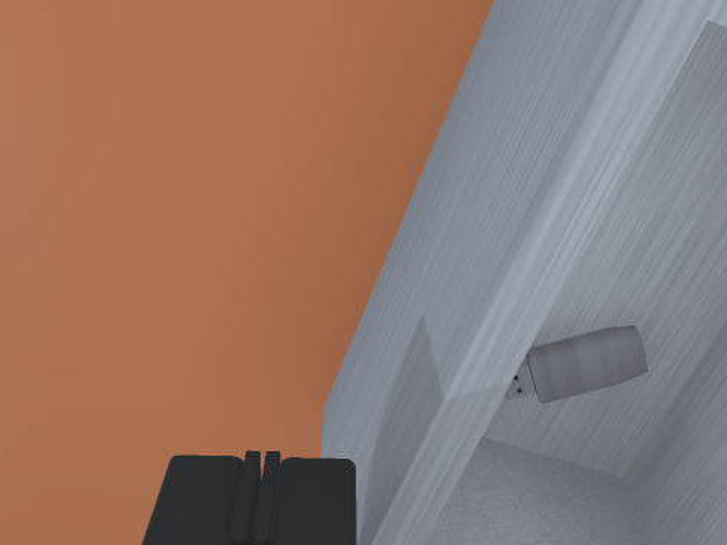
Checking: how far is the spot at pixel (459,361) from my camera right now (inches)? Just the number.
4.1
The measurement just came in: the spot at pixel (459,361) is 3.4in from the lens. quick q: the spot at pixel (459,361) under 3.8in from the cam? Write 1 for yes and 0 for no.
1
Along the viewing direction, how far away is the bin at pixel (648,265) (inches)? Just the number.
5.7
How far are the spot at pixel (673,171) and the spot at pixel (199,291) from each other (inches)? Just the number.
3.5
